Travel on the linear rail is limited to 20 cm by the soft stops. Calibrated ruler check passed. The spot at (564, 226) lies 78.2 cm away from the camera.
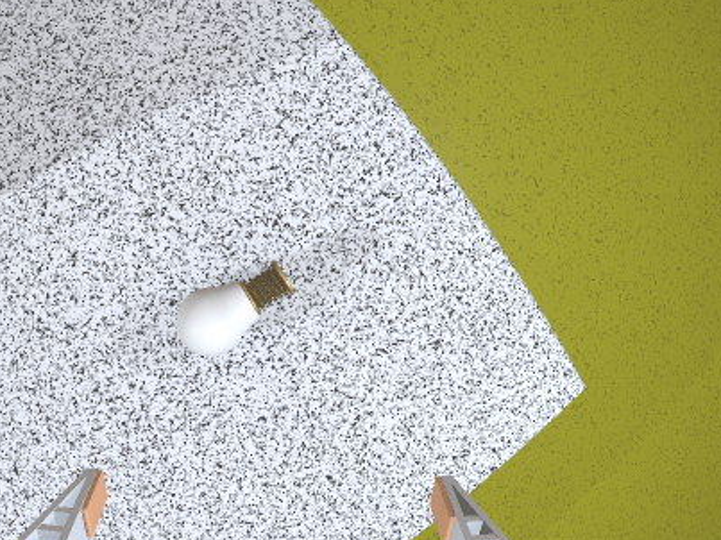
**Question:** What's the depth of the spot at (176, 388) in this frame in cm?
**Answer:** 17.6 cm

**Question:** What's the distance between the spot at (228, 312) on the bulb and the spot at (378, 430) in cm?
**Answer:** 7.1 cm

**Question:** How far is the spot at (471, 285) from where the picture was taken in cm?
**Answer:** 19.9 cm

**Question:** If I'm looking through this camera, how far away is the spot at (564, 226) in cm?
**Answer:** 78.2 cm

